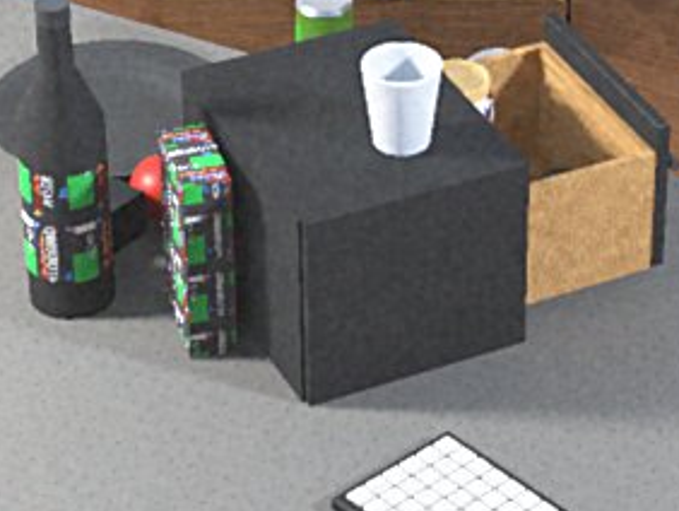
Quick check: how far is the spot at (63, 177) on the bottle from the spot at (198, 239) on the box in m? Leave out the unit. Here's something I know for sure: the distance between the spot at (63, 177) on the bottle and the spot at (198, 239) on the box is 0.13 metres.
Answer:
0.13
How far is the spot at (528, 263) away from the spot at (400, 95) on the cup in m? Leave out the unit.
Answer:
0.22
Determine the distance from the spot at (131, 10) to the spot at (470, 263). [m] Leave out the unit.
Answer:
2.19
